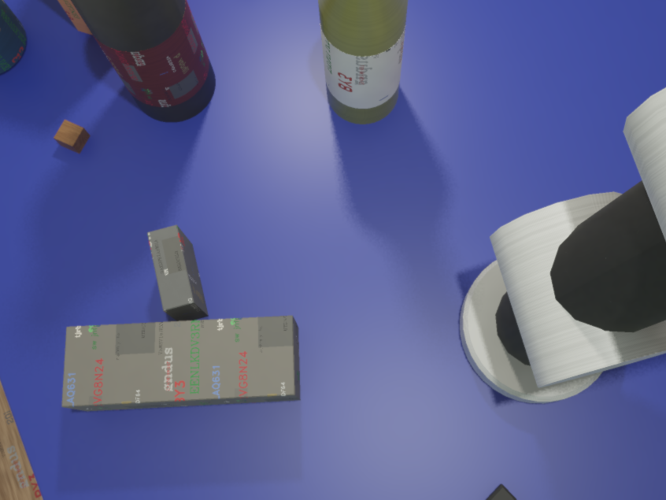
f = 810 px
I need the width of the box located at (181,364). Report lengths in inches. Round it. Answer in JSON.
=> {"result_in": 3}
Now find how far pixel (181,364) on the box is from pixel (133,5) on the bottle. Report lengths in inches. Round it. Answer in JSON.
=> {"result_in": 12}
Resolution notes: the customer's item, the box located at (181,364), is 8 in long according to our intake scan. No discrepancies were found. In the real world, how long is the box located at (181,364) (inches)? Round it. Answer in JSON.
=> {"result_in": 8}
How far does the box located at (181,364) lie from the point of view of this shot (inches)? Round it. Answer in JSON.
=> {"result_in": 28}
